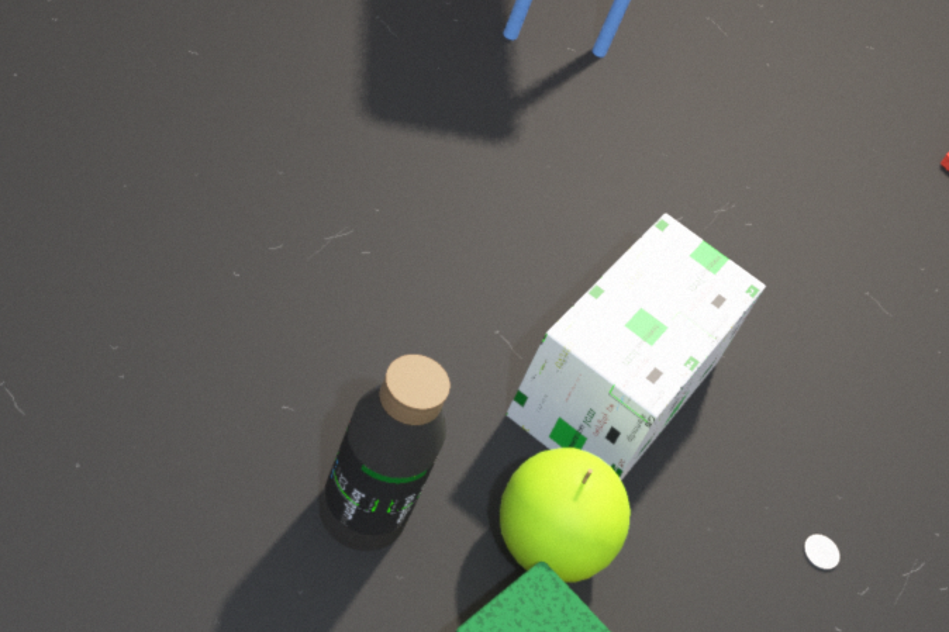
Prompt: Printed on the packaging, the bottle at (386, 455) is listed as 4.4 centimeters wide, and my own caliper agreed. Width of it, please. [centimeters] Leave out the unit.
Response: 4.4

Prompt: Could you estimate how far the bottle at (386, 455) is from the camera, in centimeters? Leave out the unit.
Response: 71

